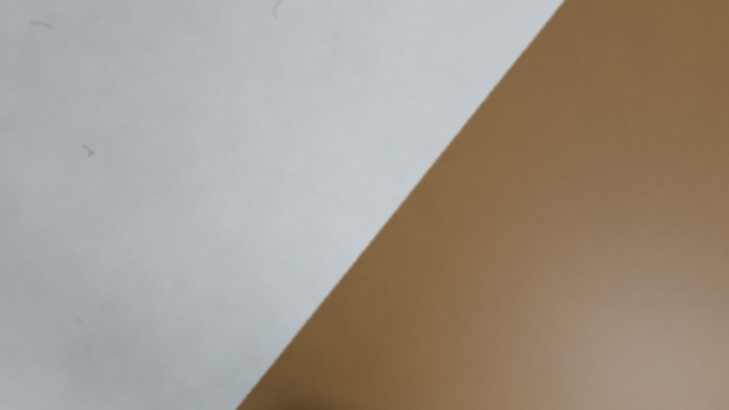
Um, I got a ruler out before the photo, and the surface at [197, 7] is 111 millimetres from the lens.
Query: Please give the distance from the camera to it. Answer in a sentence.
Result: The depth is 111 millimetres.
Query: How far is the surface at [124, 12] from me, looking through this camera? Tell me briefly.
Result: 113 millimetres.
